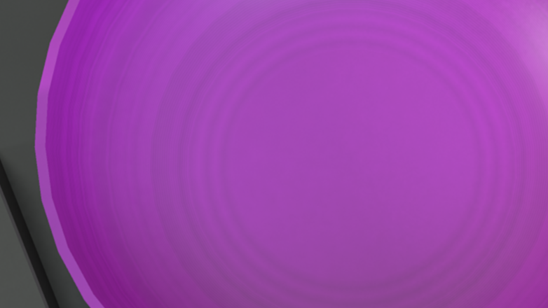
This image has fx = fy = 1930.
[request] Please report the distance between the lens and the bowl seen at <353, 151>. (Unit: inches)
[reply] 23.7 inches
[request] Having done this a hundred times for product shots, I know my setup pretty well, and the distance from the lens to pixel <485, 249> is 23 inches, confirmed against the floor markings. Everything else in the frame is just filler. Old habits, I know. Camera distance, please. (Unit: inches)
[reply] 23 inches
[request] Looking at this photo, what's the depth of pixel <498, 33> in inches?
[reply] 23.5 inches
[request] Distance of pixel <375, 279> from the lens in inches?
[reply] 23 inches
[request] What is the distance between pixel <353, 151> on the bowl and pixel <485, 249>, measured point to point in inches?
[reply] 2 inches
